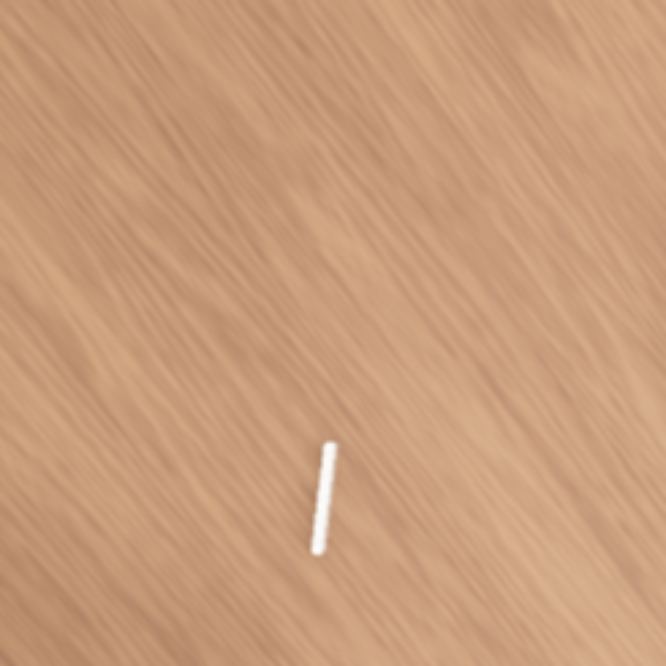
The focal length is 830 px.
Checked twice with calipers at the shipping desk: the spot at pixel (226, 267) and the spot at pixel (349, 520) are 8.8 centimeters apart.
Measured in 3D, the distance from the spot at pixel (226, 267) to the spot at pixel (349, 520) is 8.8 centimeters.
